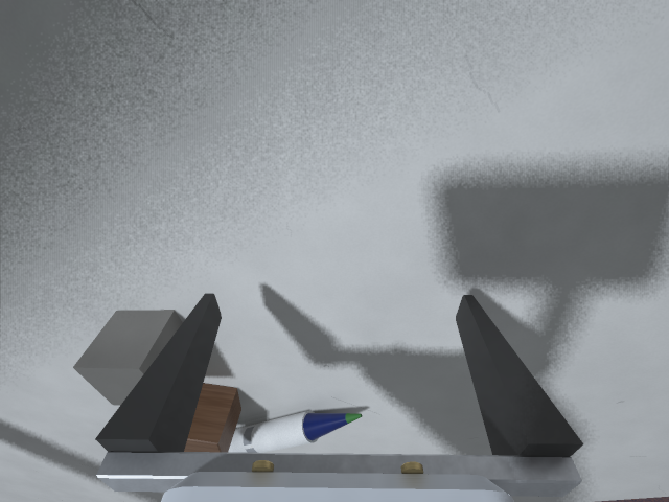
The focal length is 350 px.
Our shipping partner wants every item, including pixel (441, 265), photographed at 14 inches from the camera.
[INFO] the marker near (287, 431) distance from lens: 9 inches
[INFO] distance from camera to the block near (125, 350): 6 inches
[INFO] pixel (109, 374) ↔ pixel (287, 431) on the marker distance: 4 inches
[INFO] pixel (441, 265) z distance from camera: 5 inches
